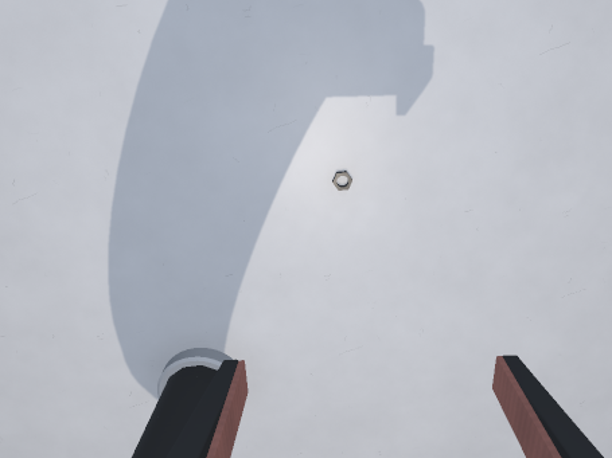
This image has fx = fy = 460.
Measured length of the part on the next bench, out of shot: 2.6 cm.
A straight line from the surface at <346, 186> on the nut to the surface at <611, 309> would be 32.2 cm long.
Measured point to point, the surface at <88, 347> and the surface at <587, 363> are 54.7 cm apart.
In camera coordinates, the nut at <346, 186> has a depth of 42.6 cm.
